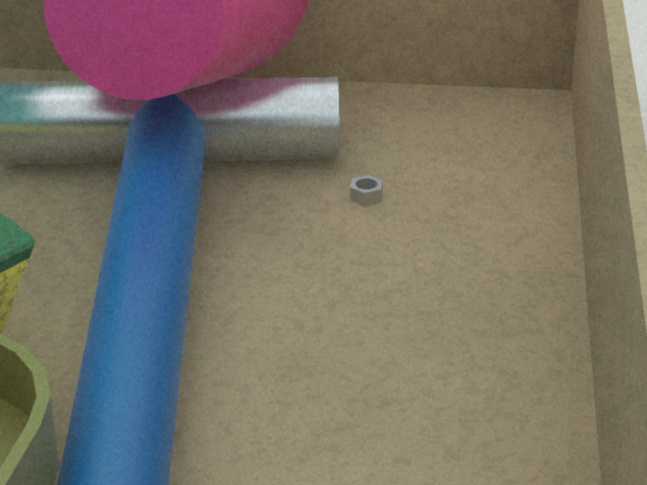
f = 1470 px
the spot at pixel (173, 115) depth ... 0.46m
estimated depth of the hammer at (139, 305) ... 0.37m
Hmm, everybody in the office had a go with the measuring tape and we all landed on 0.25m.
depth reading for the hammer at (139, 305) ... 0.25m
